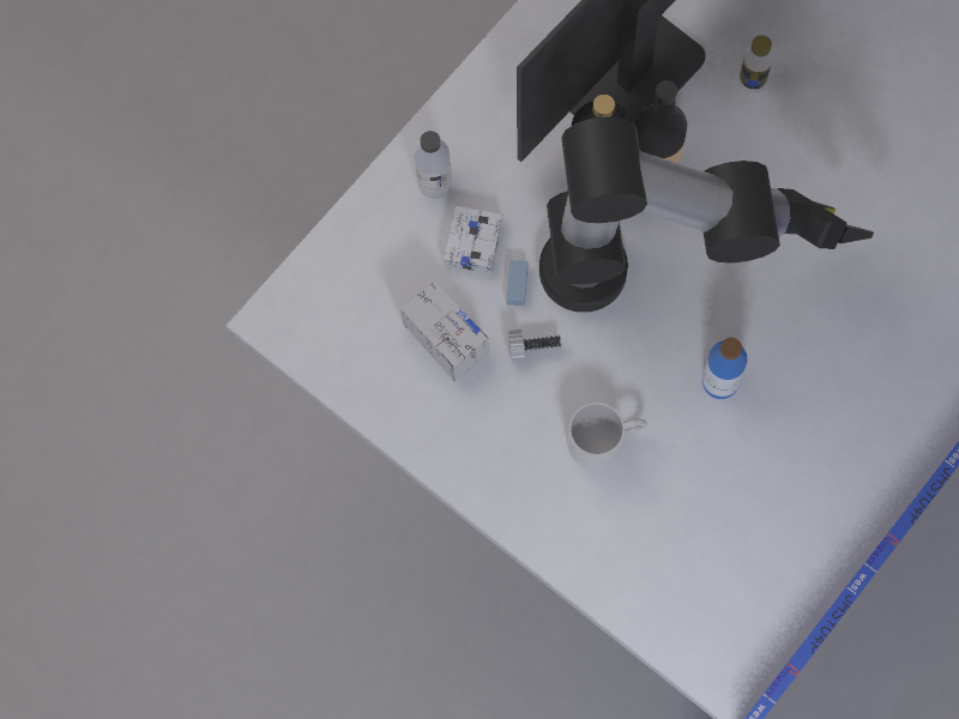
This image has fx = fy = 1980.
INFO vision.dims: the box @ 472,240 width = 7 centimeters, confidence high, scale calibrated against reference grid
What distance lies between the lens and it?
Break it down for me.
True size ~ 7.0 cm, as given
Opposite edges: (450, 234), (497, 244)
Apparent size = sqrt((497 - 450)**2 + (244 - 234)**2) = 48 px
Depth = focal length * true size / apparent size = 1980 * 7.0 / 48 = 288.8 cm
